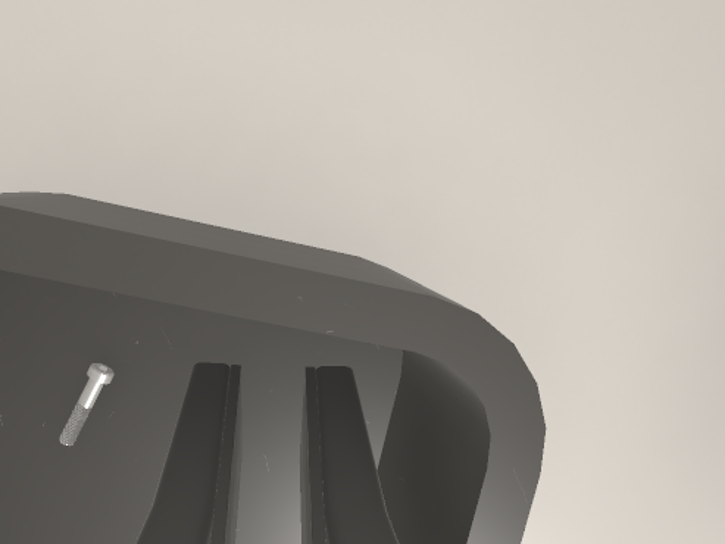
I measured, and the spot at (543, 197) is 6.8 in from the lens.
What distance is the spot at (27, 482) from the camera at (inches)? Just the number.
5.8
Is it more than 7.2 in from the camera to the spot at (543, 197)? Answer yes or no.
No.
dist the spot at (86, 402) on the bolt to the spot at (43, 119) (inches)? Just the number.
2.8
